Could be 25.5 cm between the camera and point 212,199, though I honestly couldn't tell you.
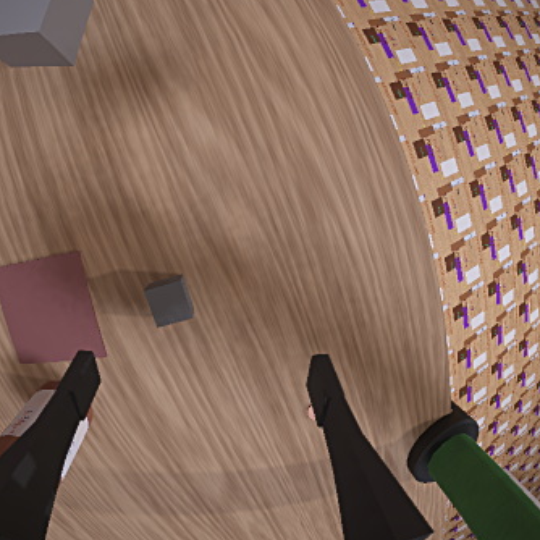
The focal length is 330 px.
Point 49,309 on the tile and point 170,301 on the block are 9.8 cm apart.
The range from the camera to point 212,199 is 21.2 cm.
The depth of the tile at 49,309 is 20.2 cm.
